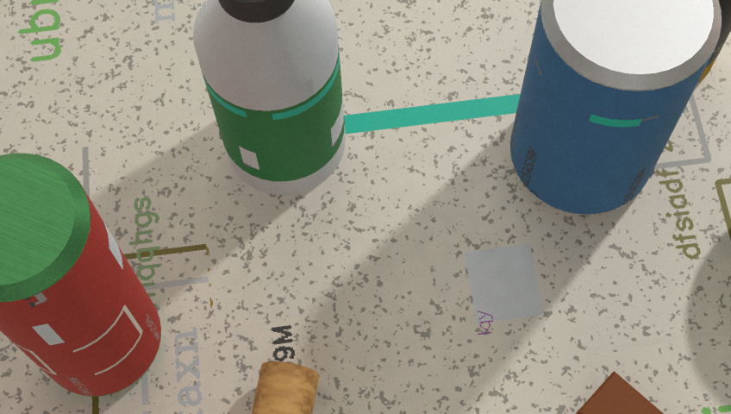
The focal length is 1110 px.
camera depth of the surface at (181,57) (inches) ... 21.4
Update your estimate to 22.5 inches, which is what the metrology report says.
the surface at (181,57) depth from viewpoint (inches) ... 22.5
